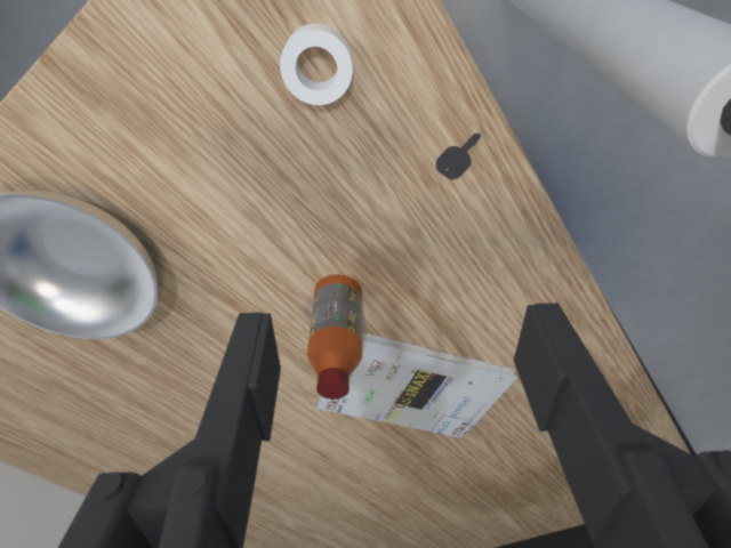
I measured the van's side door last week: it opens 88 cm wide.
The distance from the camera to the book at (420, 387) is 62 cm.
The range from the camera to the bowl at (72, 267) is 49 cm.
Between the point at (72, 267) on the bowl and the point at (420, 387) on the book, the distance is 43 cm.
